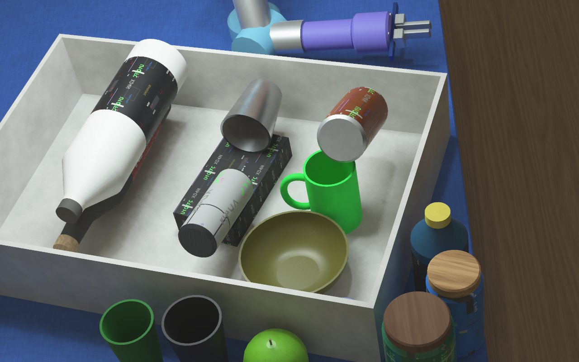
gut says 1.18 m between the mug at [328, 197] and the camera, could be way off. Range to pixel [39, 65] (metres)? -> 1.62 m from the camera.
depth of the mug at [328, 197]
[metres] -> Depth: 1.41 m.
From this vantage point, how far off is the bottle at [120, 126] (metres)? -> Its depth is about 1.45 m.
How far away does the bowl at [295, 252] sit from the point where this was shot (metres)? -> I'd estimate 1.46 m.
